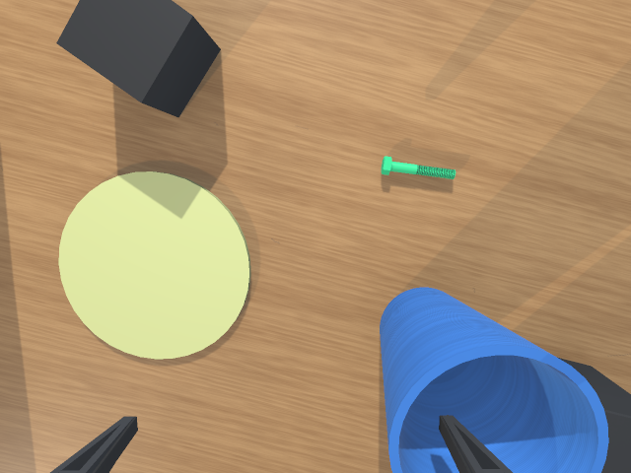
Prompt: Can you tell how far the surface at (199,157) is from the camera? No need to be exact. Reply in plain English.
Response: Somewhere near 8 inches.

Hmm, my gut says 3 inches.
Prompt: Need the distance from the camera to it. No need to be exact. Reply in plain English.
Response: 8 inches from the camera.

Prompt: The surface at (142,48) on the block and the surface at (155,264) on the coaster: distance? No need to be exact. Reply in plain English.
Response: I get 4 inches.

